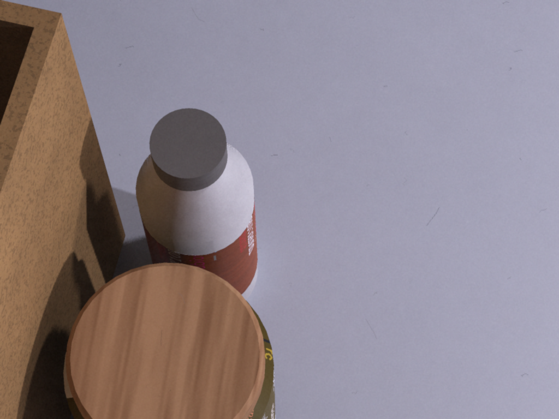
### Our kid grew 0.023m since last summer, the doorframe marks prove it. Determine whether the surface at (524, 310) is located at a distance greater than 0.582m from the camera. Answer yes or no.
Yes

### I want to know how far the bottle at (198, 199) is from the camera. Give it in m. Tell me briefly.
0.583m, roughly.

